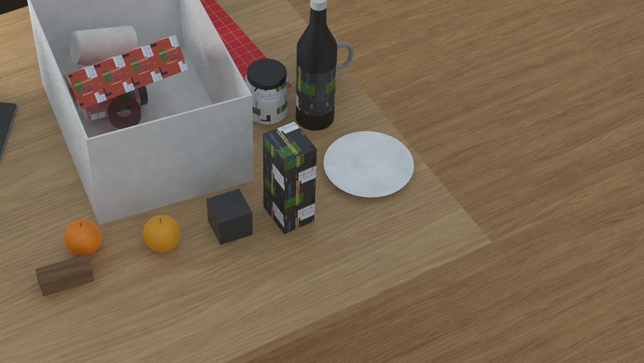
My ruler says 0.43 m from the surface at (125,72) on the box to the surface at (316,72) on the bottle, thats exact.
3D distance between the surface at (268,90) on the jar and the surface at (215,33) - 0.19 m
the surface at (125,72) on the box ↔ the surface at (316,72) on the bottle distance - 0.43 m
